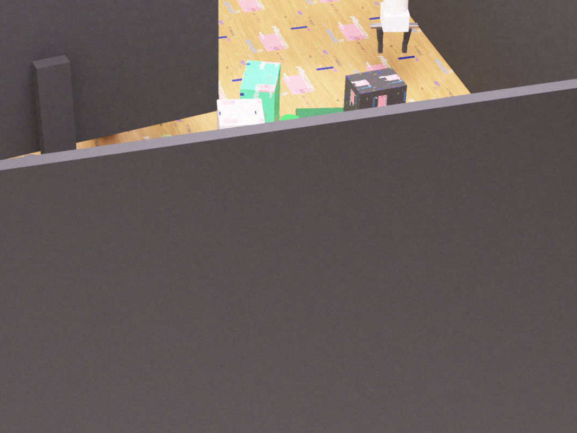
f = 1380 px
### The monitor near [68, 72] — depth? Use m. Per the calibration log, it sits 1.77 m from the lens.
1.77 m

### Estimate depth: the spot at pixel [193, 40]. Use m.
approx. 1.85 m

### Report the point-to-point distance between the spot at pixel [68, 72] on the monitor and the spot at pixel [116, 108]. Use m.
approx. 0.11 m

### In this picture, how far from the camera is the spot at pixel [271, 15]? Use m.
approx. 2.35 m

